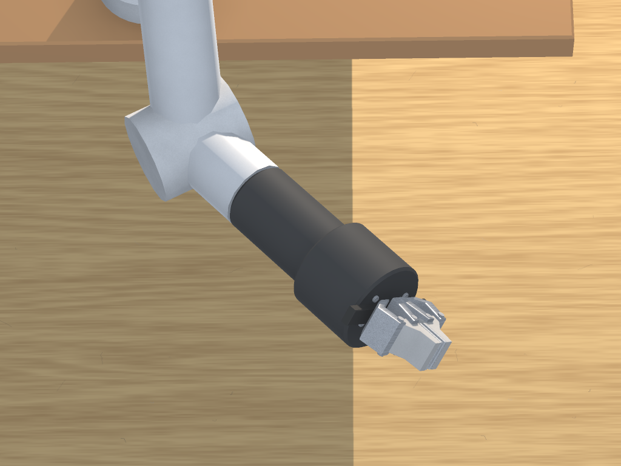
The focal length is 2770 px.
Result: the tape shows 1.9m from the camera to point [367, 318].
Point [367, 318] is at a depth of 1.9m.
